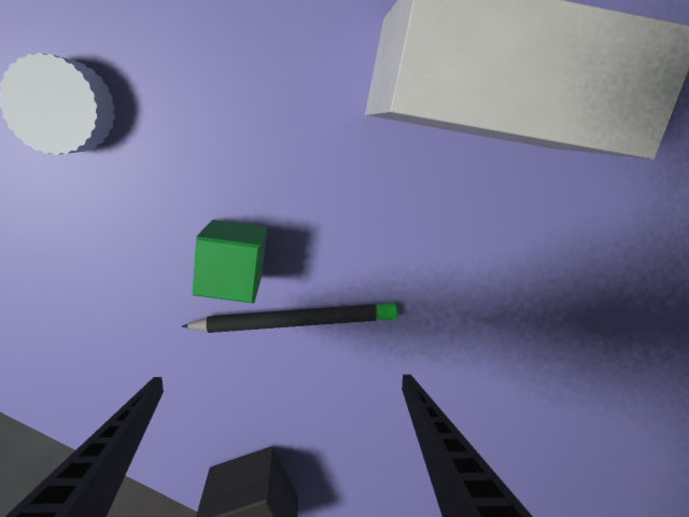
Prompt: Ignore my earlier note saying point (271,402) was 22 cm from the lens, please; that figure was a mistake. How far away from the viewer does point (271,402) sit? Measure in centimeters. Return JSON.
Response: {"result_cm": 27.9}

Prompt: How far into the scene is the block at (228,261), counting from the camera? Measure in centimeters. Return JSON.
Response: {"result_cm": 20.8}

